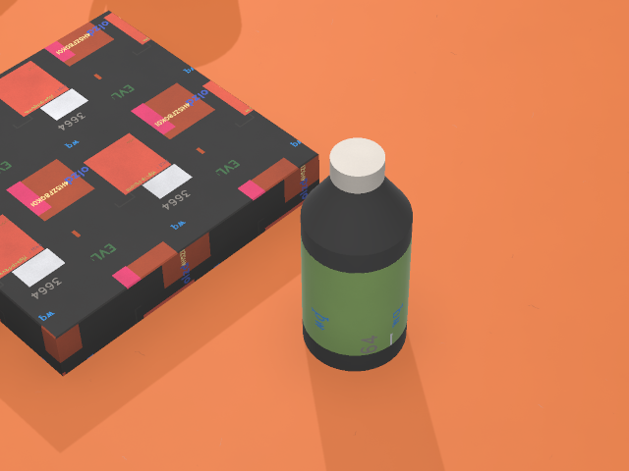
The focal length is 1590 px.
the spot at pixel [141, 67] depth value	107 cm.
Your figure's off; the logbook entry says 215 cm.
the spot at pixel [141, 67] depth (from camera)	215 cm.
